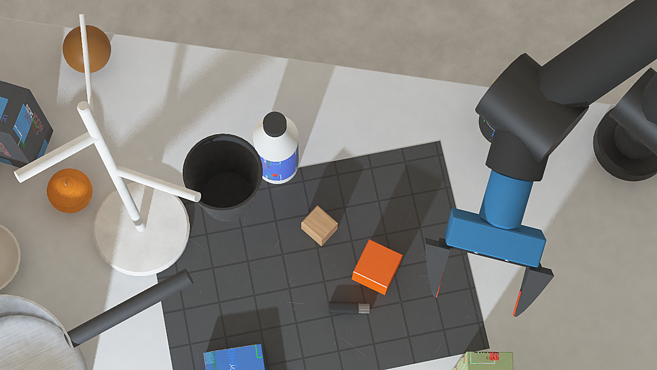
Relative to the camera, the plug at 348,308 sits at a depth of 5.7 feet.
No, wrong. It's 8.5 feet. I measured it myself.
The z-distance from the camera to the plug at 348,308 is 8.5 feet.
